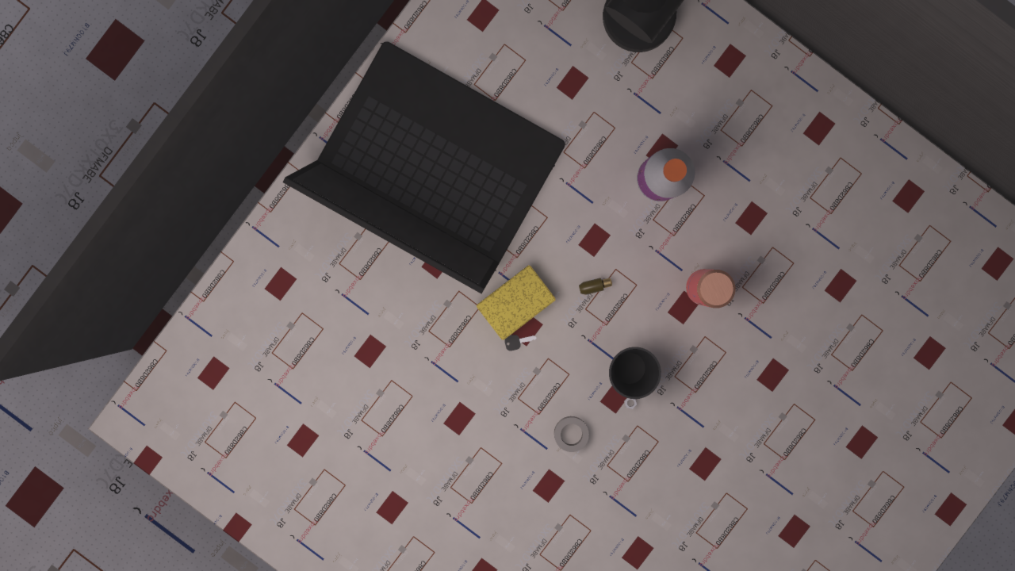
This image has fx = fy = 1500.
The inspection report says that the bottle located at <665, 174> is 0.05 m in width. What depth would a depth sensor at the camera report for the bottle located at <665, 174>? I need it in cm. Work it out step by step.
Physical size = 5.0 cm (given)
Endpoints: (655, 154), (676, 196)
Size in pixels = sqrt((676 - 655)^2 + (196 - 154)^2) = 47 px
Depth = focal length * physical size / size in pixels = 1500 * 5.0 / 47 = 159.6 cm
